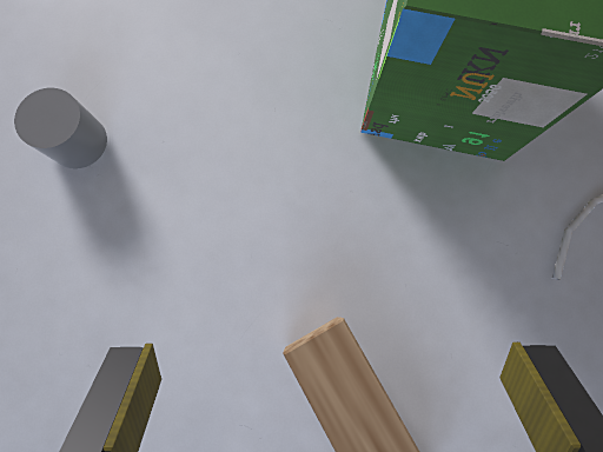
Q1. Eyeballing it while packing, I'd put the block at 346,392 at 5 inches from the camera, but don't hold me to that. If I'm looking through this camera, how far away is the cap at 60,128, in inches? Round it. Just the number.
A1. 8

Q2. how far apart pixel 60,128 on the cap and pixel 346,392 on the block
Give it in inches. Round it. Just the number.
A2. 7

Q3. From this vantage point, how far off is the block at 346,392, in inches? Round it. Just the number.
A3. 7

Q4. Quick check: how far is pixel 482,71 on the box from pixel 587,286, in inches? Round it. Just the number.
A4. 5

